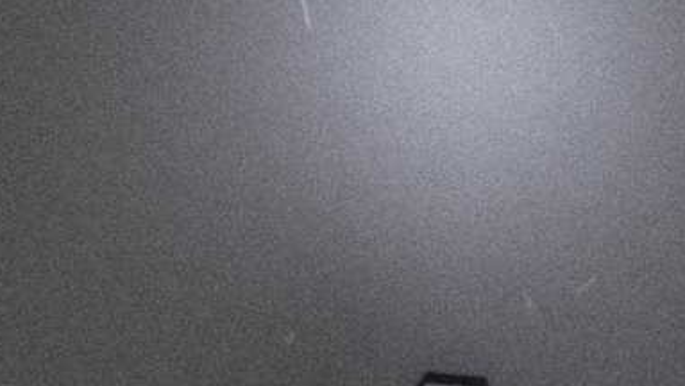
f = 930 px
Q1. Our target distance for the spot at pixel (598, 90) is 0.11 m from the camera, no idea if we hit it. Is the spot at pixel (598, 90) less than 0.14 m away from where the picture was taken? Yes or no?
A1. No.

